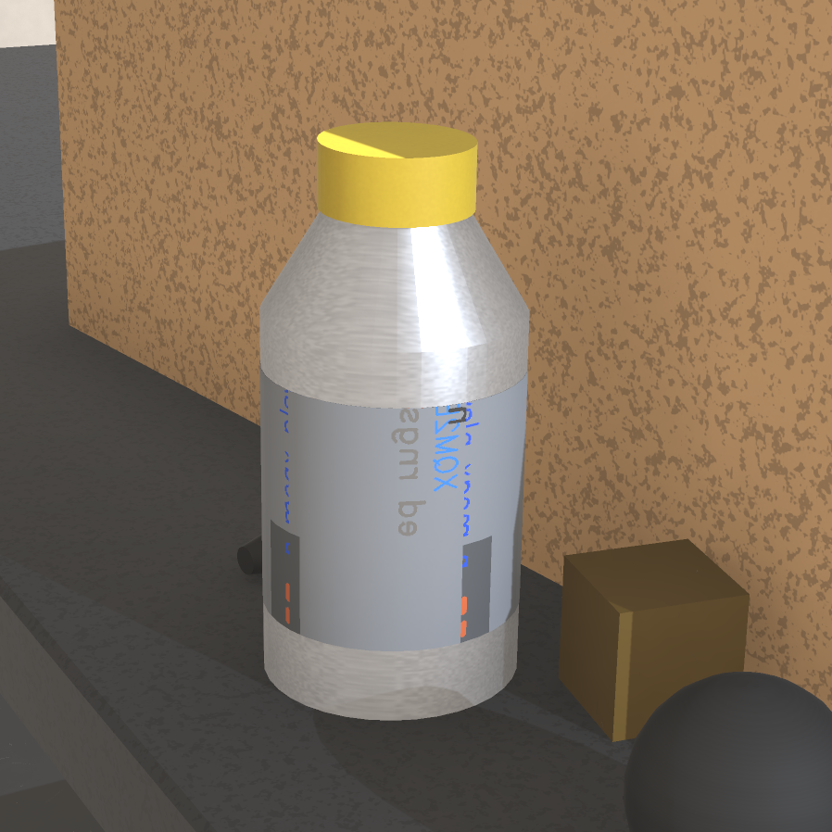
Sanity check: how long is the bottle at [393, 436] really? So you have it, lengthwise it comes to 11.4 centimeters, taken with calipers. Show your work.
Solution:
Physical size ≈ 11.4 cm (as stated)
No estimate is needed, so the answer is 11.4 cm.
